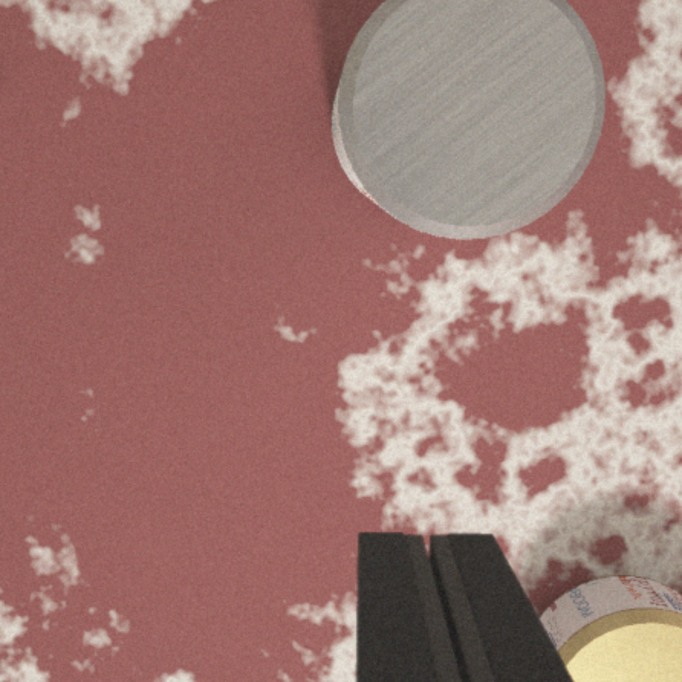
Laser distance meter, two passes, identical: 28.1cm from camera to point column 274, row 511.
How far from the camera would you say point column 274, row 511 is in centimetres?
28.1 cm.
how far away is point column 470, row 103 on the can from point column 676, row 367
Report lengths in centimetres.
Roughly 15 cm.
